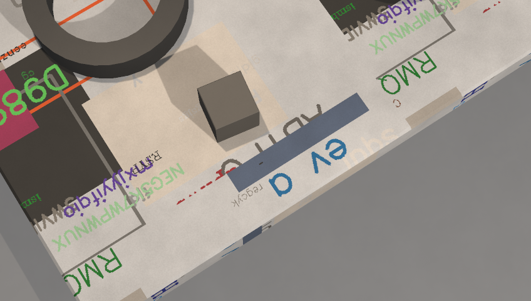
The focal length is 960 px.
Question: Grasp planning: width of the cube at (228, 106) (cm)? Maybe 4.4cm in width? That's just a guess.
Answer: 3.2

